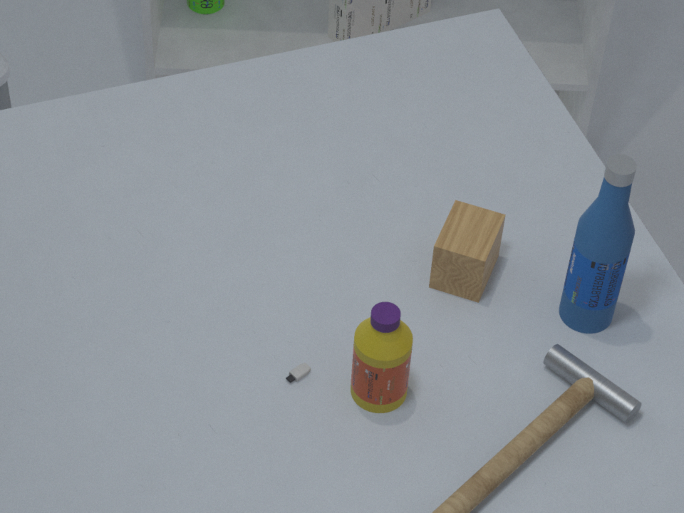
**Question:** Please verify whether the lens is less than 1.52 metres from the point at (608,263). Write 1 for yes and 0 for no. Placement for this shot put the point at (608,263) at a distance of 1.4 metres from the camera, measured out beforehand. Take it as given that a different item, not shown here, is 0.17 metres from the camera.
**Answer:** 1.

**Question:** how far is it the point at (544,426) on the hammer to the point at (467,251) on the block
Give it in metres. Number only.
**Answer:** 0.19

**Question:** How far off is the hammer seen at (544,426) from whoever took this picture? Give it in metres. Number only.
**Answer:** 1.37

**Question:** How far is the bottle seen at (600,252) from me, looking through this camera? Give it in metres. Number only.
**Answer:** 1.39

